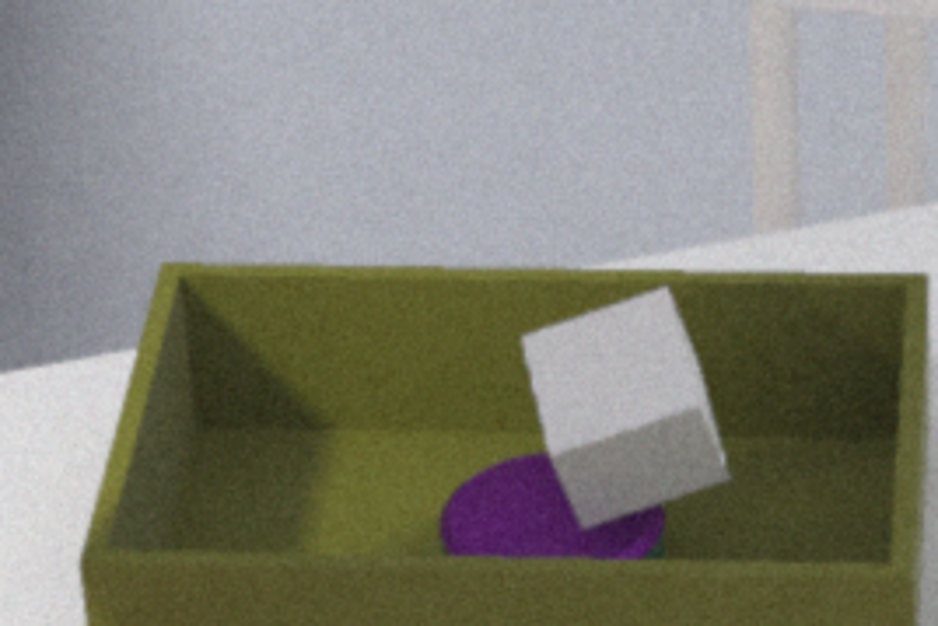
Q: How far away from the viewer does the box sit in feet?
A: The depth is 6 feet.
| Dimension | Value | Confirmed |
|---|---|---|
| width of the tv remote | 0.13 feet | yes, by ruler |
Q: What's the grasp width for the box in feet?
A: I'd put it at 0.2 feet.
